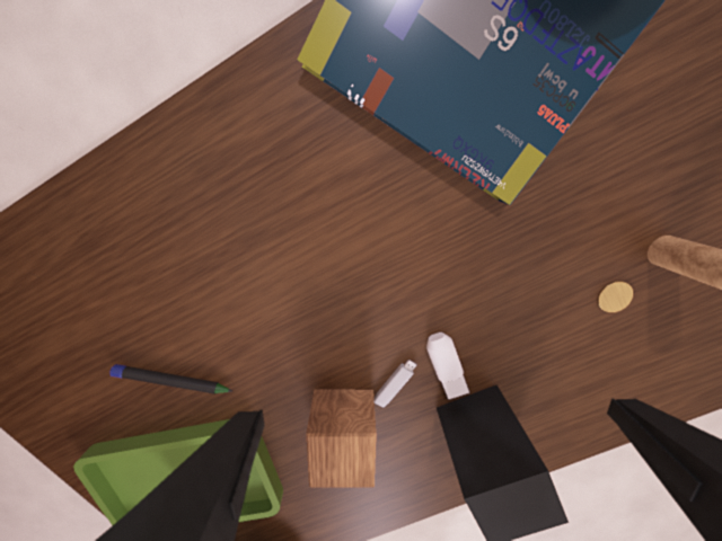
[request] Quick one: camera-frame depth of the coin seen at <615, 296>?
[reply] 9.4 inches.
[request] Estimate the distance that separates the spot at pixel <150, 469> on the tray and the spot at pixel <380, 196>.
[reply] 12.1 inches.
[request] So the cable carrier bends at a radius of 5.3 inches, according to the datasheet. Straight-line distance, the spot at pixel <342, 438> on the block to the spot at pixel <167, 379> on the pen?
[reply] 5.6 inches.
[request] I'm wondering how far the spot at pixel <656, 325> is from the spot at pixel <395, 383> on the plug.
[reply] 7.9 inches.
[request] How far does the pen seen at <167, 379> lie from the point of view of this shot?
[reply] 10 inches.
